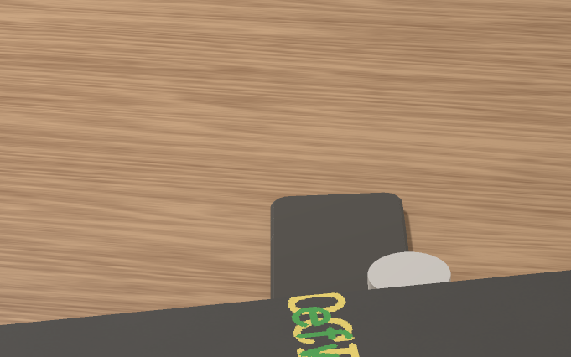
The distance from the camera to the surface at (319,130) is 0.989 metres.
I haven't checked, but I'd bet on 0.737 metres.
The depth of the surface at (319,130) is 0.989 metres.
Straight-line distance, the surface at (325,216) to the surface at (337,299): 0.432 metres.
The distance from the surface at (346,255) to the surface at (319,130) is 0.148 metres.
